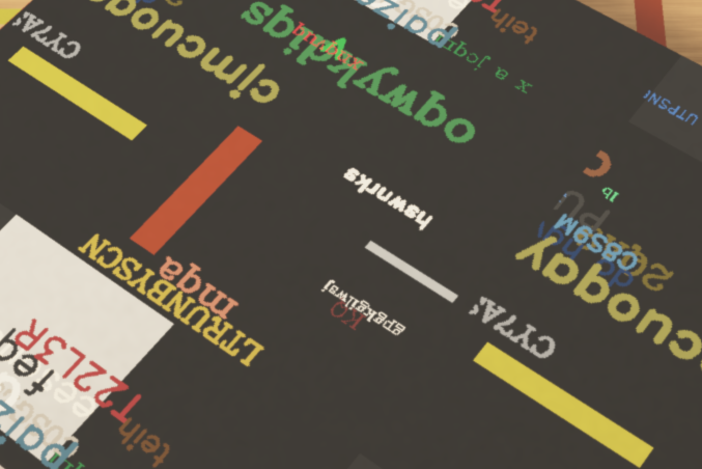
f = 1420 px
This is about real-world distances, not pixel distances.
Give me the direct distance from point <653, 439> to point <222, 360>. 101 millimeters
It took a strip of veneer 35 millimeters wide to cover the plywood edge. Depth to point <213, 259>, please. 349 millimeters
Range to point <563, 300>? 342 millimeters
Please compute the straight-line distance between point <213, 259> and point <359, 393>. 51 millimeters
